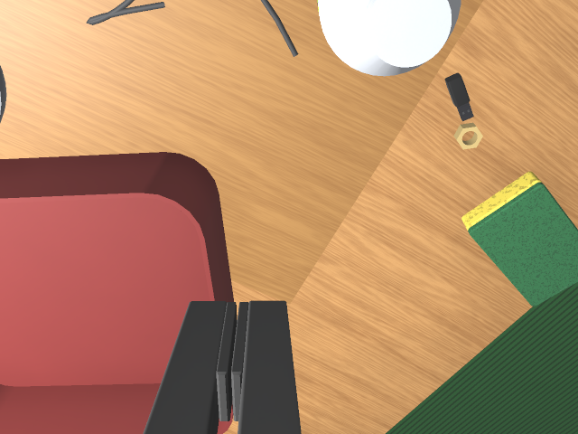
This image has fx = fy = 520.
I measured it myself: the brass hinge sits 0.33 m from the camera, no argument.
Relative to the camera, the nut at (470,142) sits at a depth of 0.376 m.
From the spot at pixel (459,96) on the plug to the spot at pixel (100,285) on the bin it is 0.325 m.
